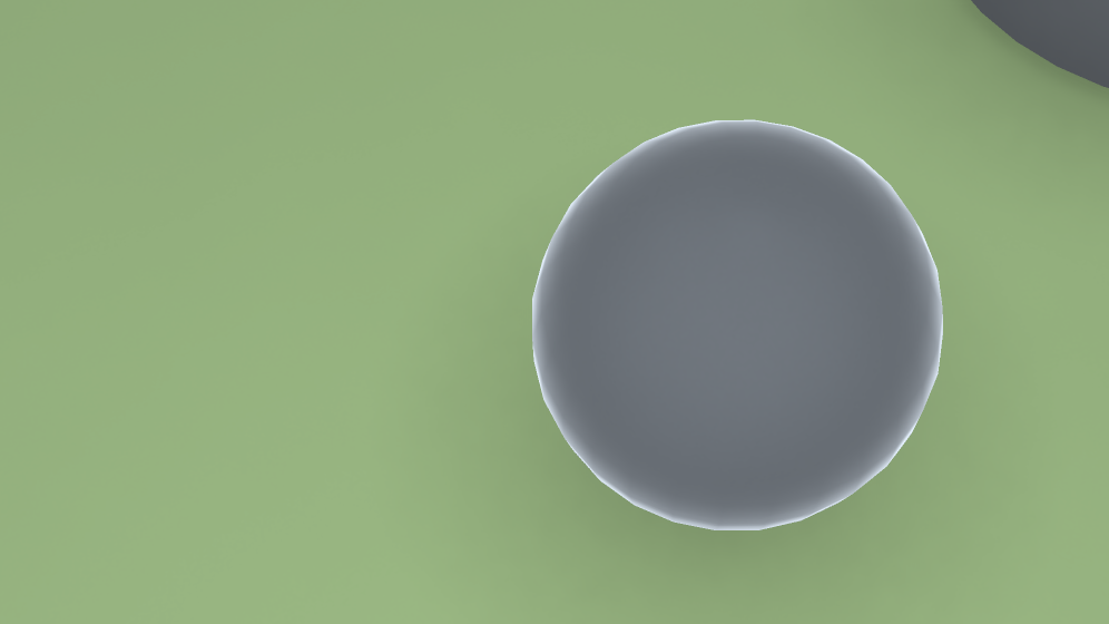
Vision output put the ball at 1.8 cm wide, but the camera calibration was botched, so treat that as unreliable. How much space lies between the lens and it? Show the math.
Actual size ≈ 6.3 cm
Endpoints: (532, 325), (942, 325)
Apparent size = 942 - 532 = 410 px
Focal length ≈ 1400 px
Distance from the camera = focal length × actual size / apparent size = 1400 × 6.3 / 410 = 21.5 cm
